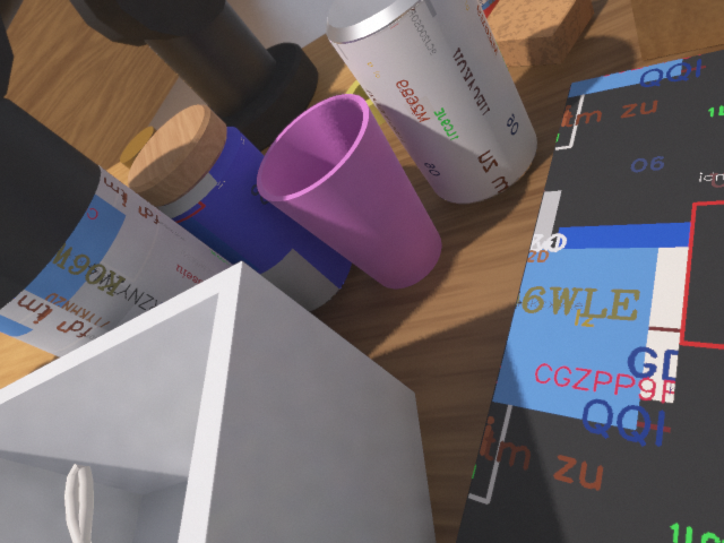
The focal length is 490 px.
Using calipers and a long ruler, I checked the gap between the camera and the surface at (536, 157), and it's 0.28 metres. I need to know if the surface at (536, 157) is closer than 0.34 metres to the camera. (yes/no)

yes

